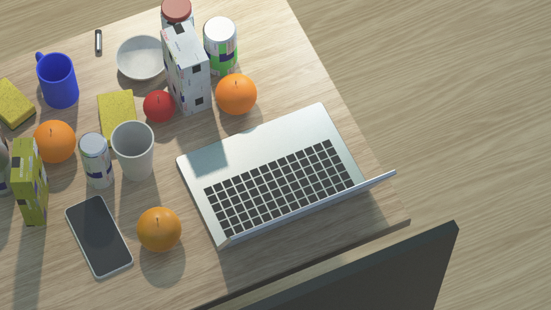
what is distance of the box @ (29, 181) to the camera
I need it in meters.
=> 2.1 m
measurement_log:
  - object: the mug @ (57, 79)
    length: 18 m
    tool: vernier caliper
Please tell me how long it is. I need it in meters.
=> It looks closer to 0.11 m, so I'd double-check that 18 m.
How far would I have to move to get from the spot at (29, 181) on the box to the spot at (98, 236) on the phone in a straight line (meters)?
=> 0.2 m
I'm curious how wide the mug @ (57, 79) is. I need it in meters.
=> 0.07 m
